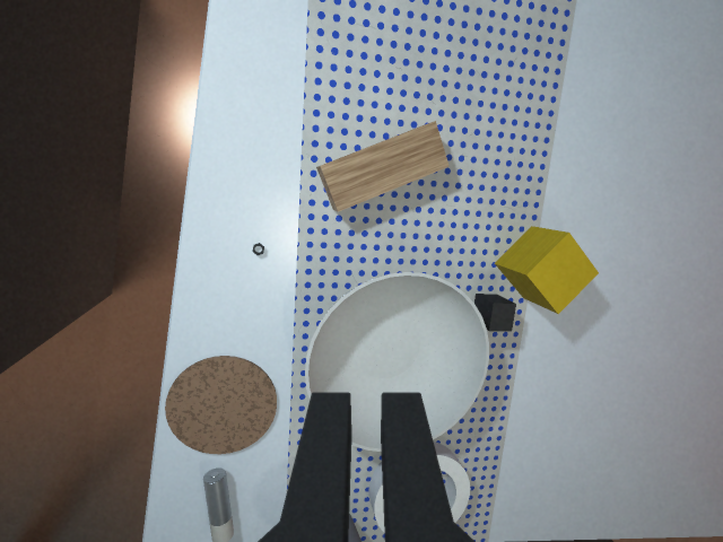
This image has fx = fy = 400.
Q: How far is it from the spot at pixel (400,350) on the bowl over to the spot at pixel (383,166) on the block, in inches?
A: About 7.2 in
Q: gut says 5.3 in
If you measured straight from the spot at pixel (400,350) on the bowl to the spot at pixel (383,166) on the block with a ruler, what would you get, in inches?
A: About 7.2 in
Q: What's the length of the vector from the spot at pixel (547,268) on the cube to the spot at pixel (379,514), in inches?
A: About 12 in
